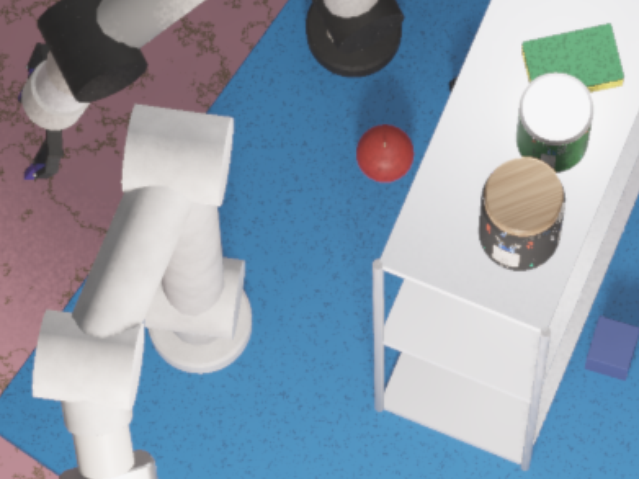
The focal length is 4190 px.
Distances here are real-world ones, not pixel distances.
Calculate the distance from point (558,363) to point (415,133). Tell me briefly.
About 0.32 m apart.
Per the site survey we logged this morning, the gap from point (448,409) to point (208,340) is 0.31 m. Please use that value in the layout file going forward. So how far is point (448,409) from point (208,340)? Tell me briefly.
Using the given value, 0.31 m.
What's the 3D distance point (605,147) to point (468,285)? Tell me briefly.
It comes to 0.22 m.
